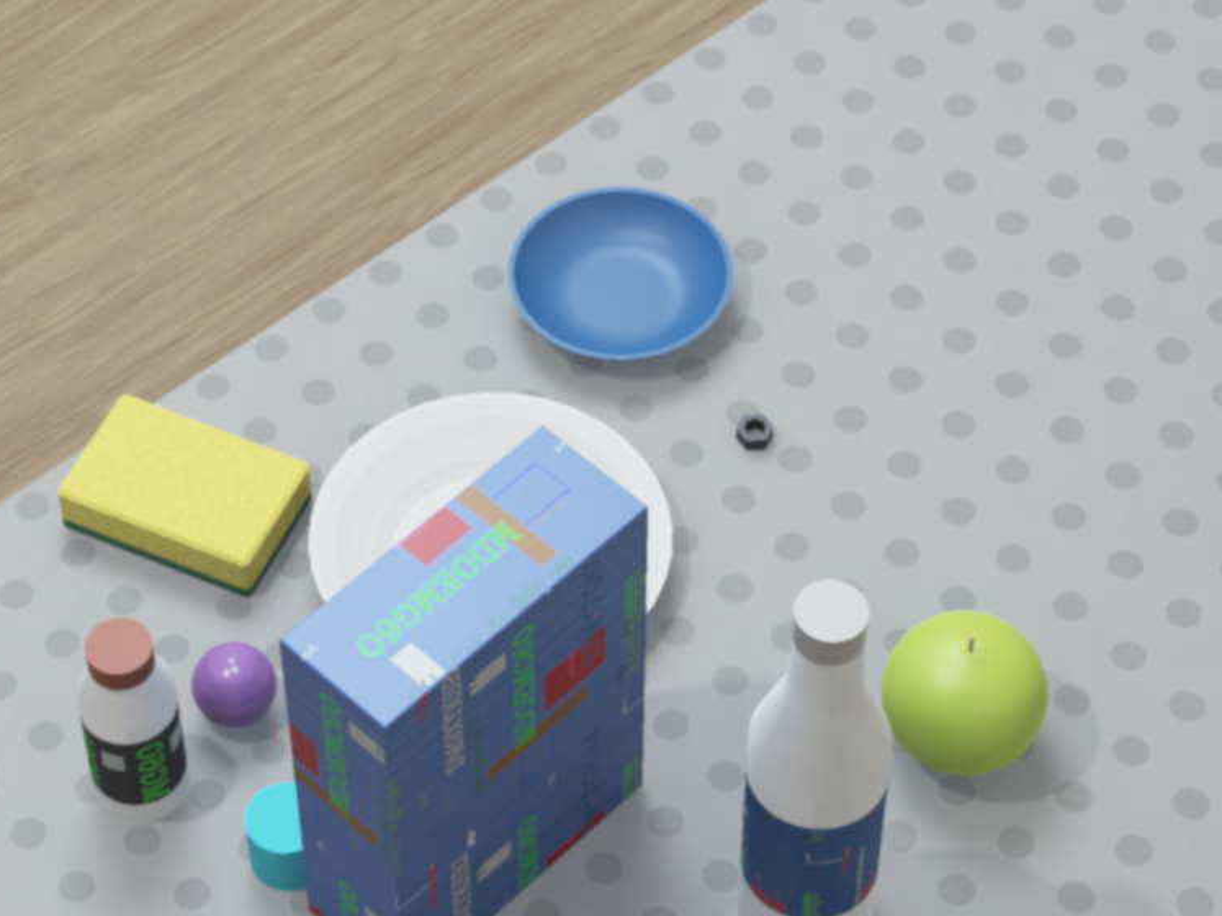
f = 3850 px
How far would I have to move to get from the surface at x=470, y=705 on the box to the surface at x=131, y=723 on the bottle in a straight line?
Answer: It's about 0.19m.
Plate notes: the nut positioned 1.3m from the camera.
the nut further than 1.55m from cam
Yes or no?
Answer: no
